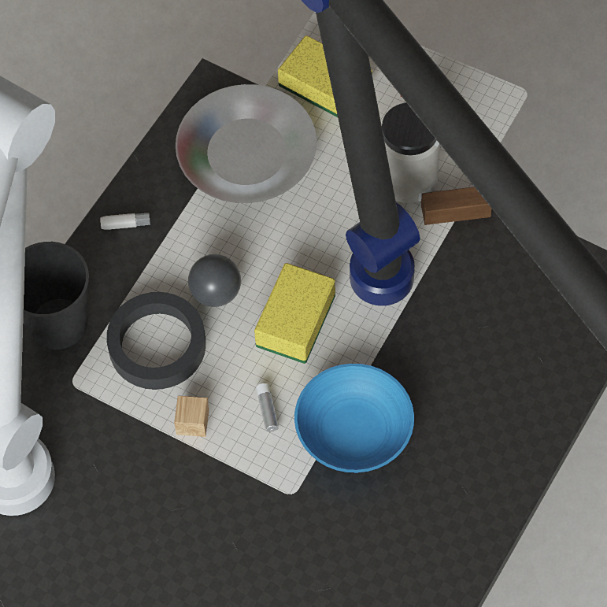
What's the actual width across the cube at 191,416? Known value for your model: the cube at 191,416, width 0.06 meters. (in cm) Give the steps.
Physical size = 6.0 cm, as given
Answer: 6.0 cm
